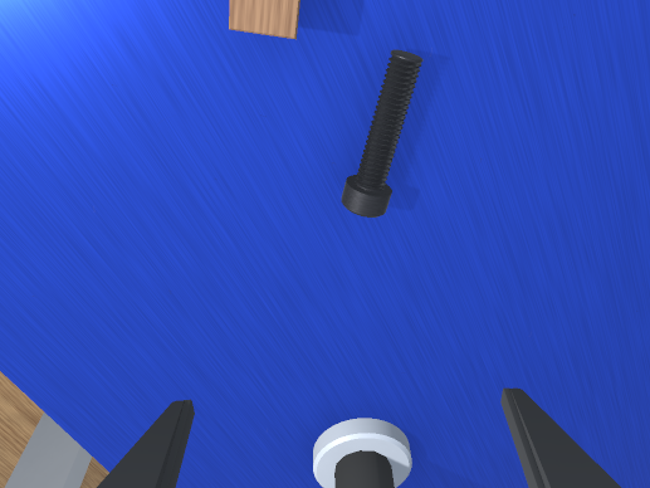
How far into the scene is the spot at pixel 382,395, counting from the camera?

492 millimeters.

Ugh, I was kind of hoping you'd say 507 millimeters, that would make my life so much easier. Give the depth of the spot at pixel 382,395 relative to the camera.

492 millimeters.

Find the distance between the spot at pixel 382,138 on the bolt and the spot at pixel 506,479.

389 millimeters.

